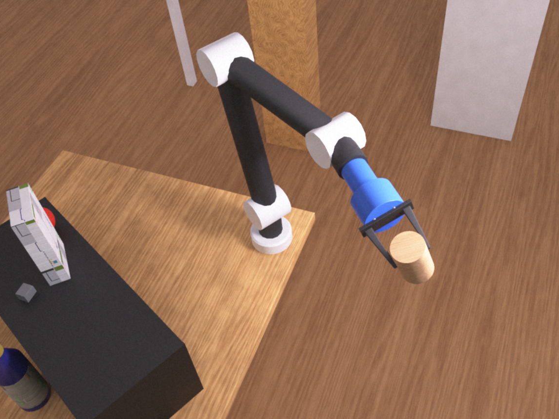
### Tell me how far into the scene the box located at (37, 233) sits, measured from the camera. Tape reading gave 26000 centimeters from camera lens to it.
That 26000 centimeters doesn't fit this picture. I'd estimate 105.1 centimeters.

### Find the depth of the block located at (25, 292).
112.6 centimeters

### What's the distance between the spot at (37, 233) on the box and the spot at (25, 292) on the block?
14.1 centimeters

